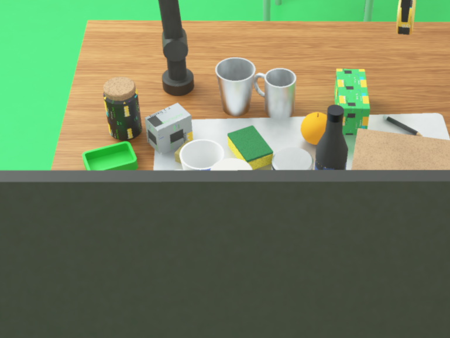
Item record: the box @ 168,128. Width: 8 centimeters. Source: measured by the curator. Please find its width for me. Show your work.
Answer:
True size = 8.0 cm (your figure)
No estimate is needed, so the answer is 8.0 cm.
